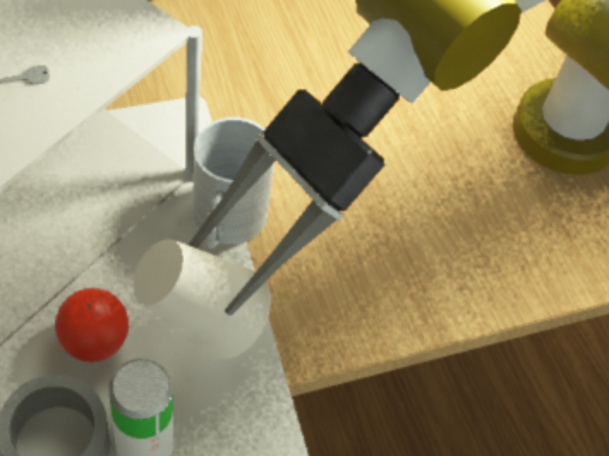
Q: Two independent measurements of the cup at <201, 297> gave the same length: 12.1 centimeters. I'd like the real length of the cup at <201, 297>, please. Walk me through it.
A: Physical span = 12.1 cm (your figure)
No estimate is needed, so the answer is 12.1 cm.
